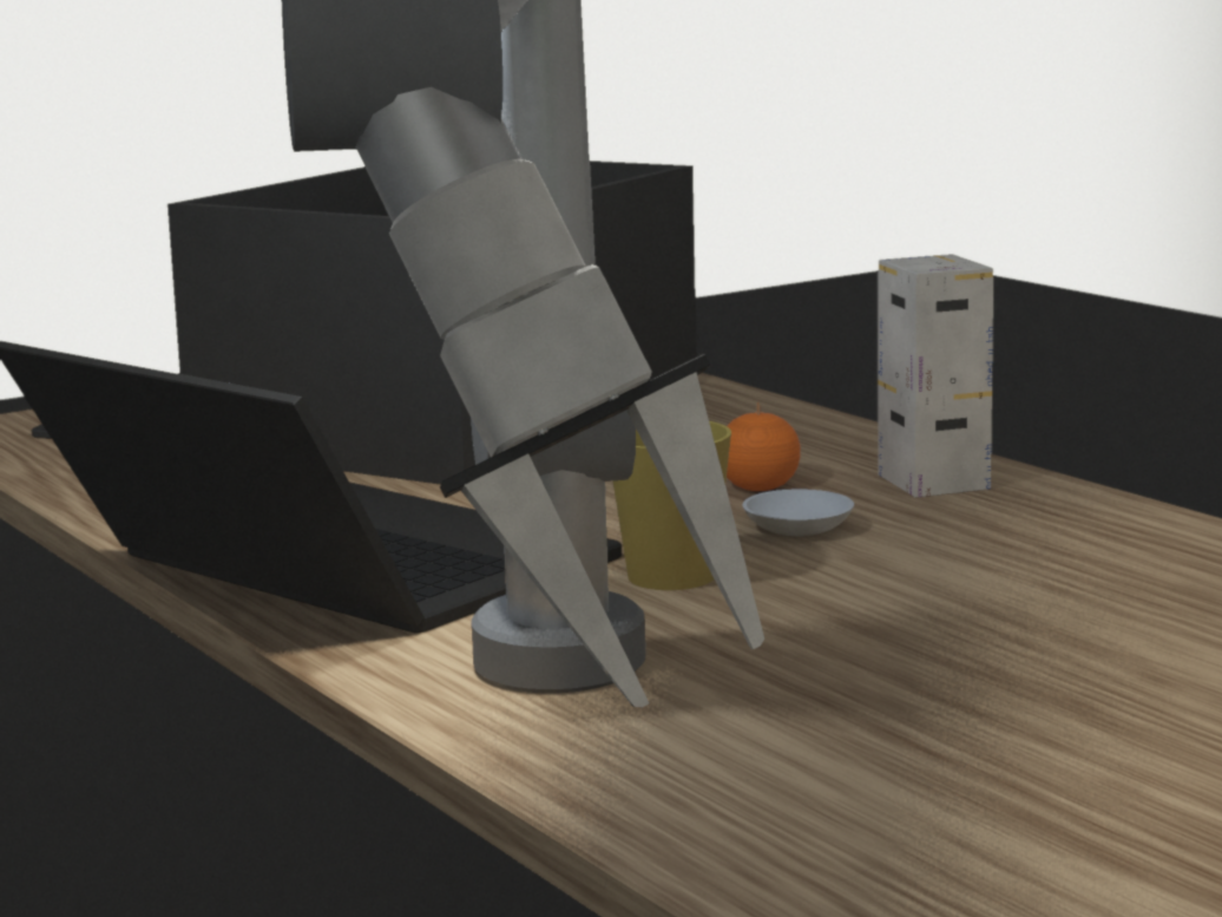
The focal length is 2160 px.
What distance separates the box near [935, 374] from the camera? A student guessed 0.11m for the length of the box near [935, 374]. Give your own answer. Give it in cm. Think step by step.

Real size ≈ 19.1 cm
Endpoints: (935, 255), (935, 495)
Apparent size = 495 - 255 = 240 px
Distance from the camera = focal length · real size / apparent size = 2160 · 19.1 / 240 = 171.9 cm
